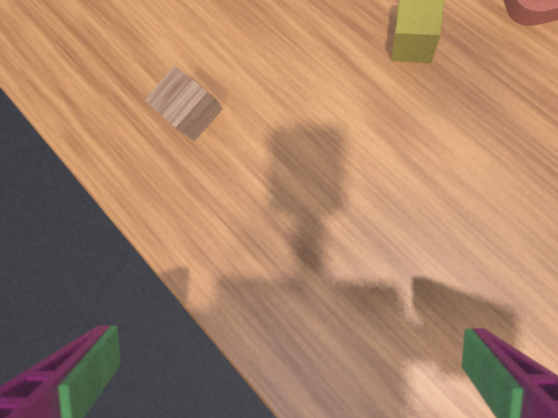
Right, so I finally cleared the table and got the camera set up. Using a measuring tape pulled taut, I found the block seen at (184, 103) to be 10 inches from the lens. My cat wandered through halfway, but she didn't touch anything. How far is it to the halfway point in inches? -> 5 inches
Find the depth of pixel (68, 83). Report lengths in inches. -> 12.1 inches
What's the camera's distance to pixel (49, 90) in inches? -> 12.3 inches
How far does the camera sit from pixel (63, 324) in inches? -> 58.5 inches
